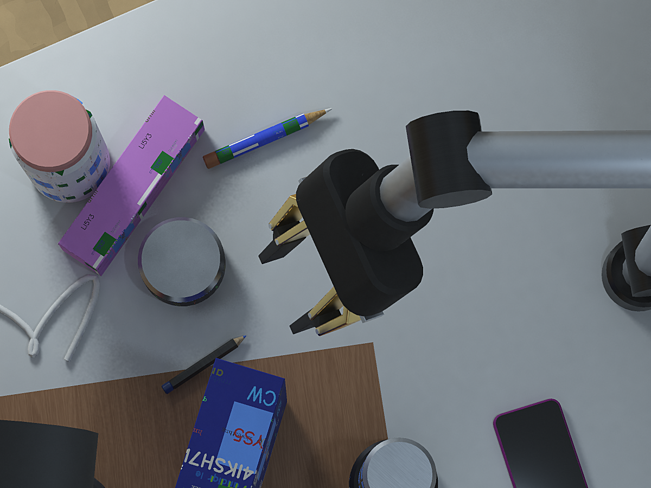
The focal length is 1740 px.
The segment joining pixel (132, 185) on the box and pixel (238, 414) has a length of 0.3 m.
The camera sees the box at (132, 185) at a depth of 1.7 m.
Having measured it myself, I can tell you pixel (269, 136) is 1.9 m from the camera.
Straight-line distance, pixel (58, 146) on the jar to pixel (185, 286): 0.2 m.
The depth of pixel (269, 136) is 1.9 m.
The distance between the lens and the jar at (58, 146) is 1.8 m.
